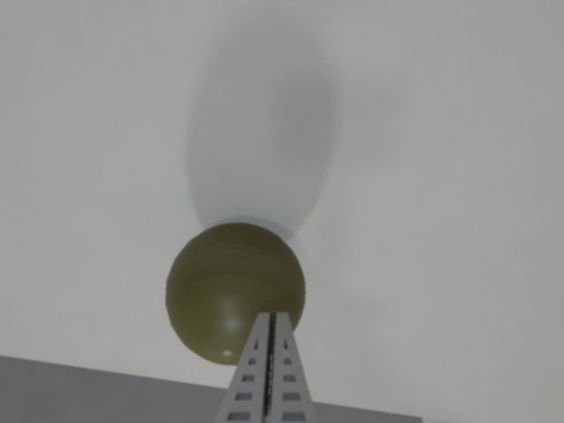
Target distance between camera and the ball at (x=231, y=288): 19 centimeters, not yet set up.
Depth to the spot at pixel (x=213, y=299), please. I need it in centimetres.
14.4 centimeters
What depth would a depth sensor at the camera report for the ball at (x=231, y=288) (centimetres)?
14.5 centimeters
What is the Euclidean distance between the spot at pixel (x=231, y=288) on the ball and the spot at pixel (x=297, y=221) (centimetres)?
6.2 centimeters
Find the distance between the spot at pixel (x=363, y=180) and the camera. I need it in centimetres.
17.8 centimeters
